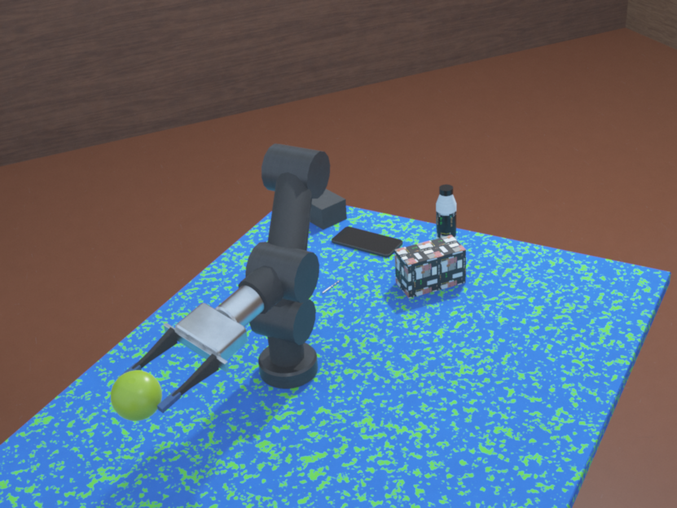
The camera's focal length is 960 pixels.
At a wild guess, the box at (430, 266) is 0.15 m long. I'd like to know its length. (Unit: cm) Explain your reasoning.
Distance from the camera ≈ 193.5 cm
Edge pixels: (395, 275), (465, 257)
Span in the image = √((465 − 395)² + (275 − 257)²) = 72 px
True span = distance from the camera × span in the image ÷ focal length = 193.5 × 72 ÷ 960 = 14.5 cm
